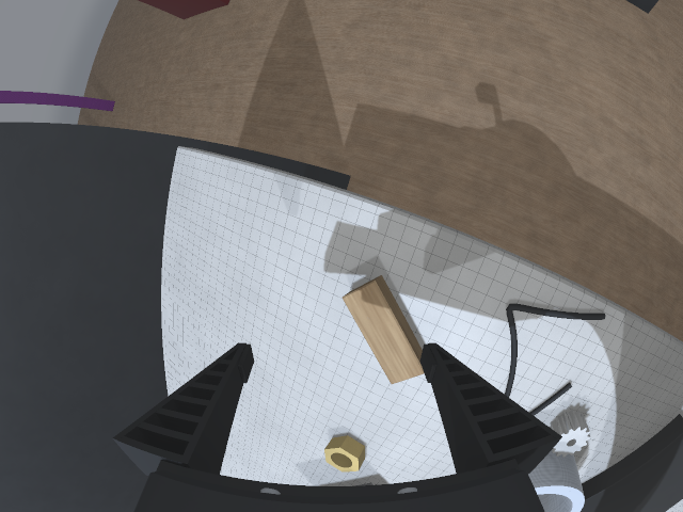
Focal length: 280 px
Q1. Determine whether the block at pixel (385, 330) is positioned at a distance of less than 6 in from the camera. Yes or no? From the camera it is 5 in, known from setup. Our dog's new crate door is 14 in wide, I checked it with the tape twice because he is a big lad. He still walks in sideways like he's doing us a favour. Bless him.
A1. yes

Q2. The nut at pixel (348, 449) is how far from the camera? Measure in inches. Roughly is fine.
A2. approx. 6 in

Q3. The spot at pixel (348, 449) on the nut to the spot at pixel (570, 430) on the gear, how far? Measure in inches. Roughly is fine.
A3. approx. 5 in

